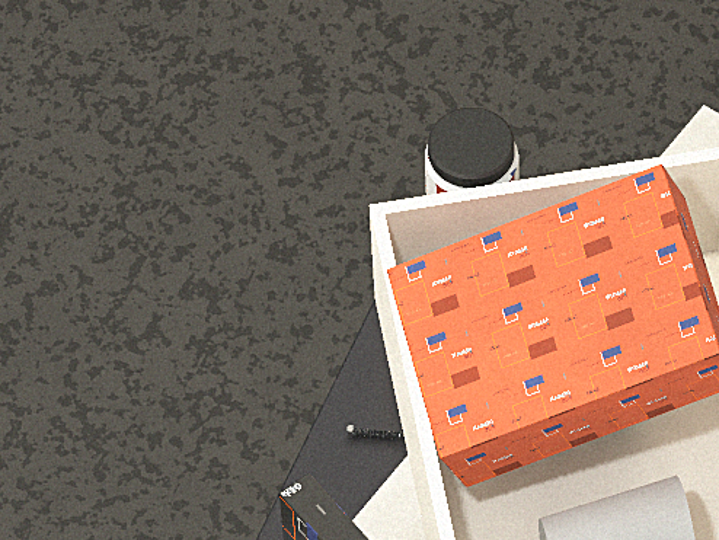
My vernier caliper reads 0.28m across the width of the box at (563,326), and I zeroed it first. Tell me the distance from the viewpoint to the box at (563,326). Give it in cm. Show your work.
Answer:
Physical span ≈ 28.0 cm (from the question)
Endpoints: (418, 380), (706, 272)
Span in pixels = √((706 − 418)² + (380 − 272)²) = 308 px
Focal length ≈ 4940 px
Depth = focal length × physical span ÷ span in pixels = 4940 × 28.0 ÷ 308 = 449.1 cm
